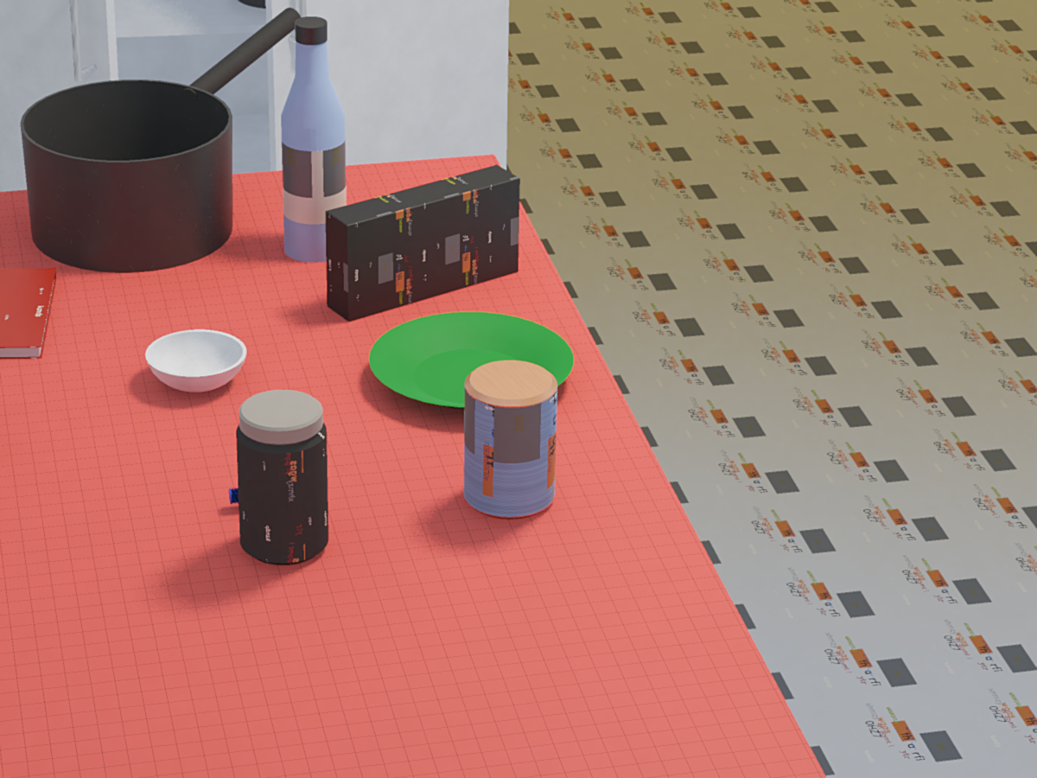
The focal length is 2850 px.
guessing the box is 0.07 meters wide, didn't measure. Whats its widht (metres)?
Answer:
0.1 meters or so.
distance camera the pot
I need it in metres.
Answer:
I'd say 2.64 meters.
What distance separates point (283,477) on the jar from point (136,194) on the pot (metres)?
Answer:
Approximately 0.55 meters.
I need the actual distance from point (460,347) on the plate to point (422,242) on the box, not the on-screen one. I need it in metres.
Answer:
Around 0.12 meters.
